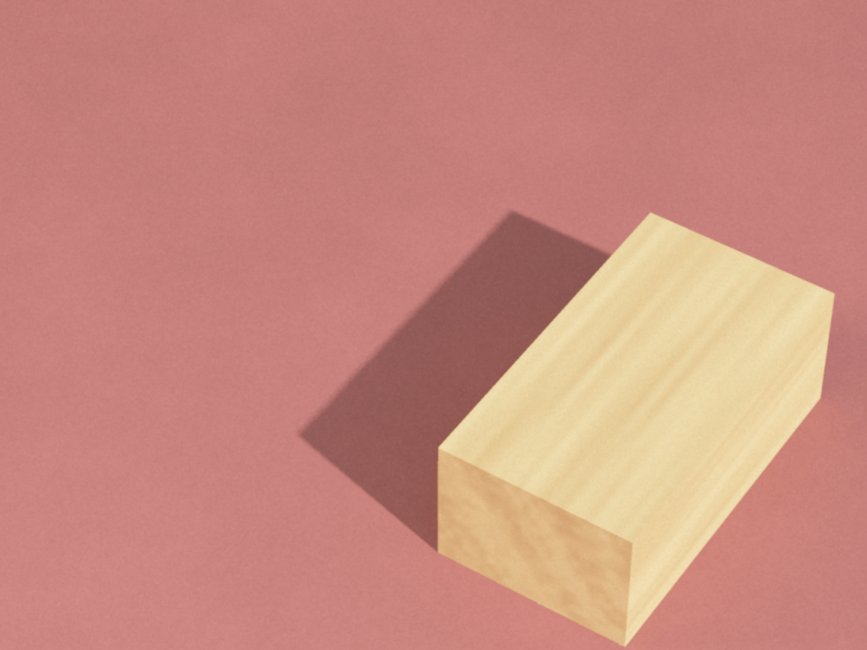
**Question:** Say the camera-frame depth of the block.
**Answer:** 45.8 centimetres

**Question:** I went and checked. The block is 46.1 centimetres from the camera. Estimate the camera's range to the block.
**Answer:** 46.1 centimetres

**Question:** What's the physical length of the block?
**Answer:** 7.1 centimetres

